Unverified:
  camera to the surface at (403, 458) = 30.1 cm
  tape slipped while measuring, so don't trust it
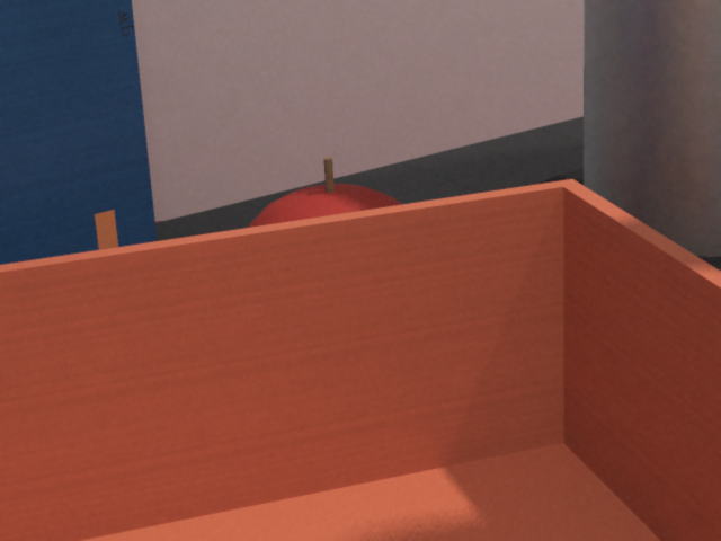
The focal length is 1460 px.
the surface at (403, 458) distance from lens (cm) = 37.9
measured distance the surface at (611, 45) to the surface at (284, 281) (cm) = 13.5
